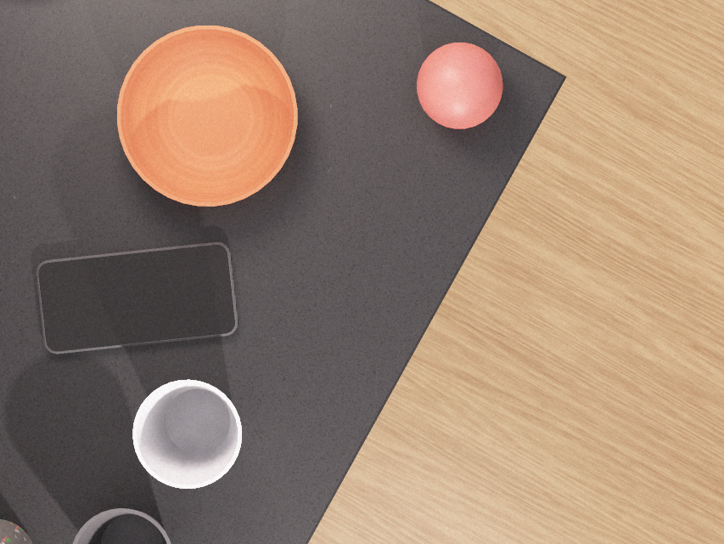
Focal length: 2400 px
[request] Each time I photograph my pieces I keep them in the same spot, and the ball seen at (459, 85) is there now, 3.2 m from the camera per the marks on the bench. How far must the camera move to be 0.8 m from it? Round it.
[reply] 2.4 m
